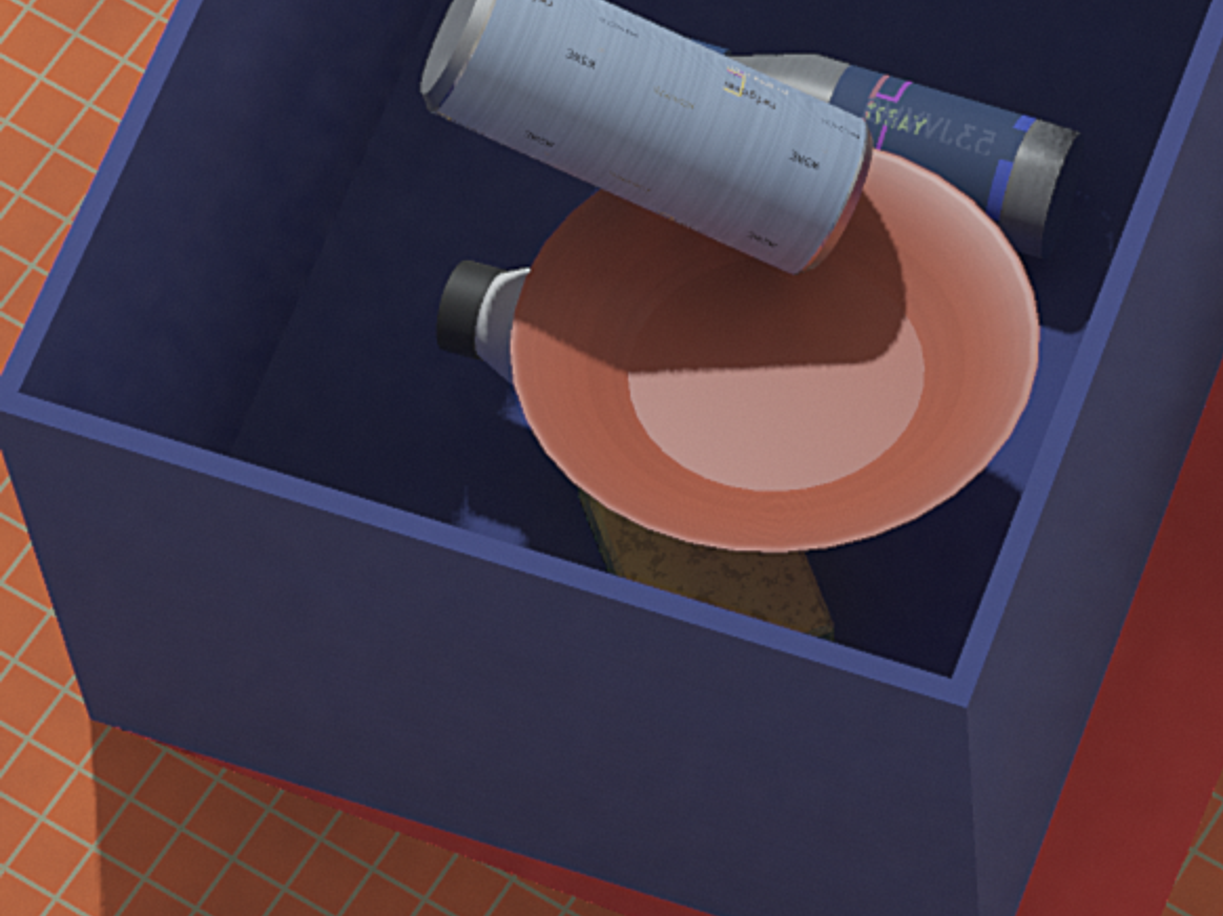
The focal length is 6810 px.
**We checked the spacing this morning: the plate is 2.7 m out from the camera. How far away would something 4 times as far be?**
10.8 m

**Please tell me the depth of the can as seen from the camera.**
~2.7 m

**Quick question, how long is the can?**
~0.2 m

